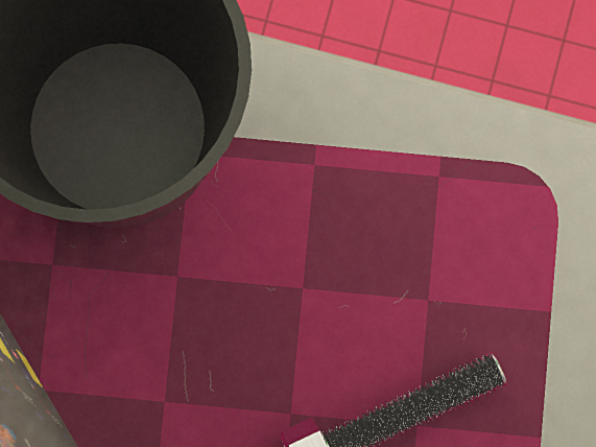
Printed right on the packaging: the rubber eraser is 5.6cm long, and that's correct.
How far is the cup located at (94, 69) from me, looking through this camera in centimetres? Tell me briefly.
Seen from the camera, the cup located at (94, 69) lies at a depth of 66.2cm.
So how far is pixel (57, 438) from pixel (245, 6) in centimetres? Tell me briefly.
From pixel (57, 438) to pixel (245, 6) it is 104.1cm.
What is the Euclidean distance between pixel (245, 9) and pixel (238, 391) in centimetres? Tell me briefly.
The direct distance between pixel (245, 9) and pixel (238, 391) works out to 96.9cm.
